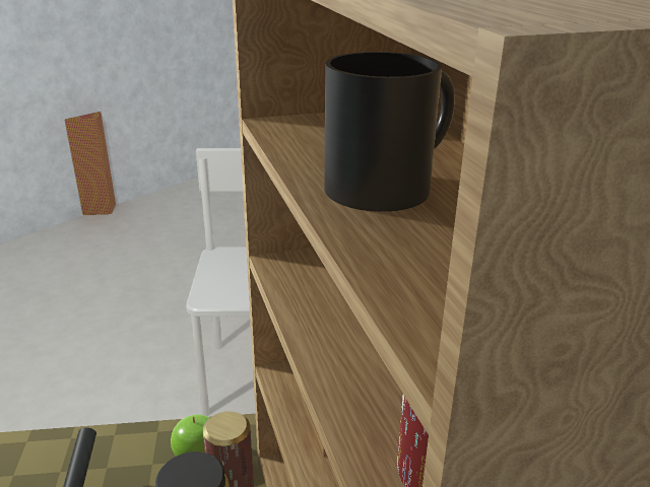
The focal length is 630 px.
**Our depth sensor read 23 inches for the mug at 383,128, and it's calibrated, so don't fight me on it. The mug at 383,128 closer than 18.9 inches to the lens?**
No

